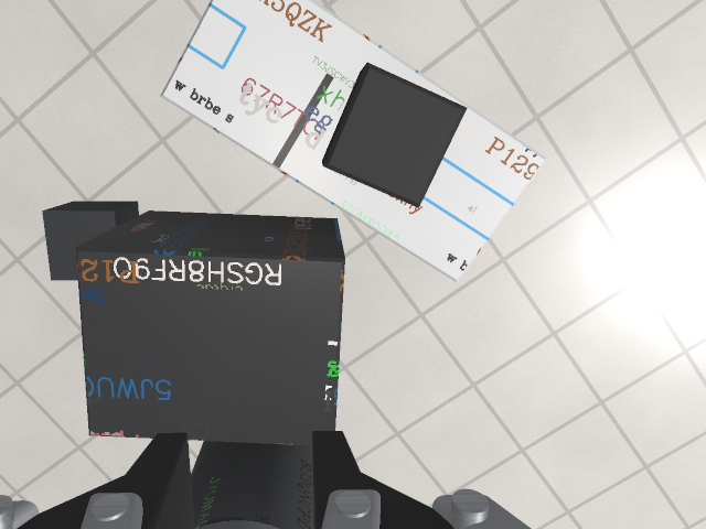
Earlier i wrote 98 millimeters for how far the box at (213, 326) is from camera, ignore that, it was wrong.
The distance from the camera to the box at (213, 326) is 127 millimeters.
